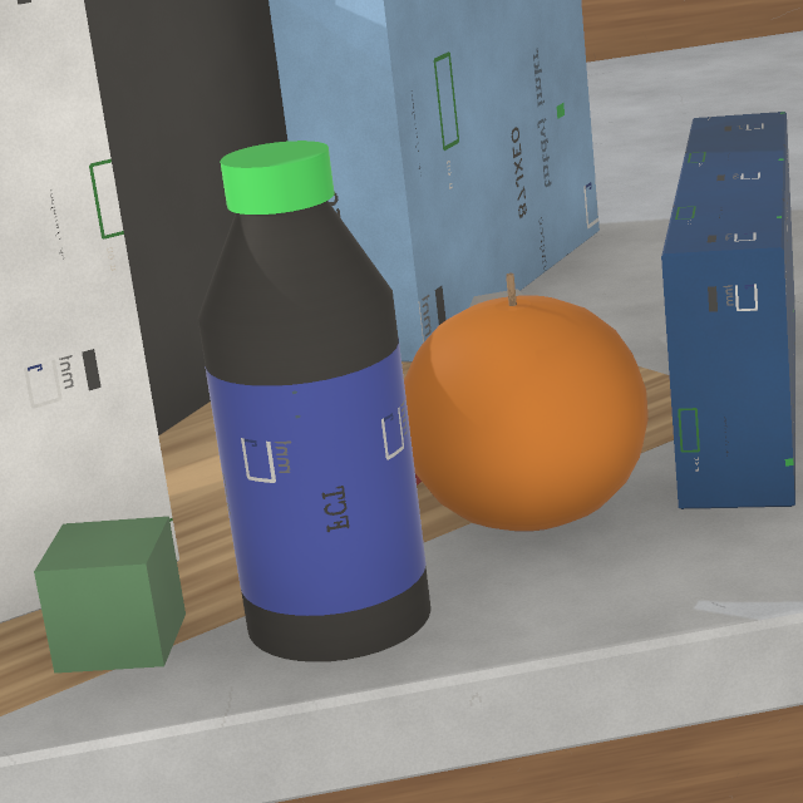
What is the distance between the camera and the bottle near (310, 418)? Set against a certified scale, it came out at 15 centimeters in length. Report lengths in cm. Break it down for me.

Real size = 15.0 cm, as given
Edge pixels: (274, 144), (340, 659)
Size in pixels = √((340 - 274)² + (659 - 144)²) = 519 px
Focal length ≈ 1860 px
Distance from the camera = focal length · real size / size in pixels = 1860 · 15.0 / 519 = 53.8 cm
